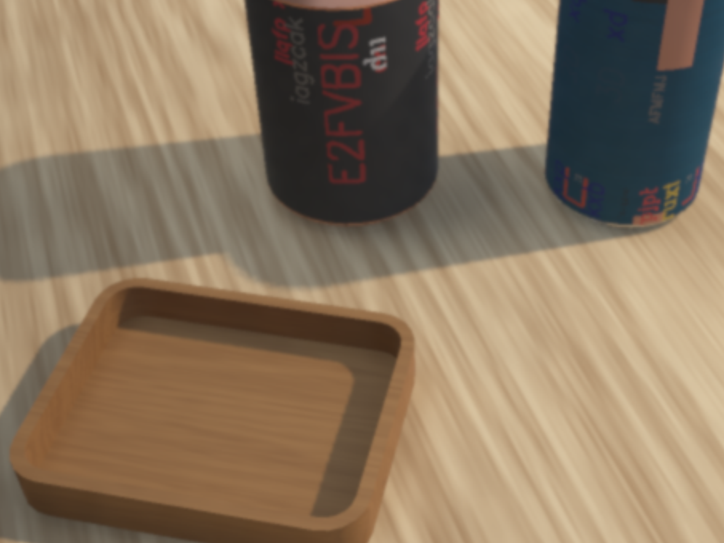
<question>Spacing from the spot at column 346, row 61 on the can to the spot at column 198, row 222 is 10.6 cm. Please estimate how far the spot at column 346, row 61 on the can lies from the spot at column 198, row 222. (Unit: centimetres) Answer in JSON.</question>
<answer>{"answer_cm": 10.6}</answer>
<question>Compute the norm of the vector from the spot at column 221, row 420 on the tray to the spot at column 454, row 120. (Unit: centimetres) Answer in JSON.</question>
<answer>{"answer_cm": 19.5}</answer>
